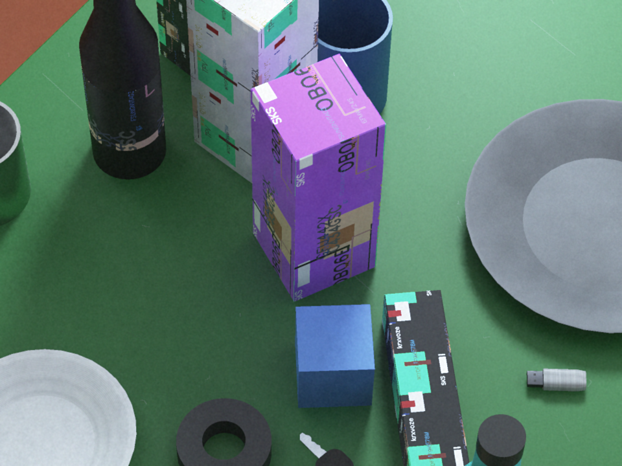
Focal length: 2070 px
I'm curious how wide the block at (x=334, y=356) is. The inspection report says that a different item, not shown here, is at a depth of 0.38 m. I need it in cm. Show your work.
Distance from the camera ≈ 151.6 cm
Opposite edges: (296, 357), (373, 354)
Apparent size = √((373 − 296)² + (357 − 354)²) = 77 px
Real size = distance from the camera × apparent size ÷ focal length = 151.6 × 77 ÷ 2070 = 5.6 cm
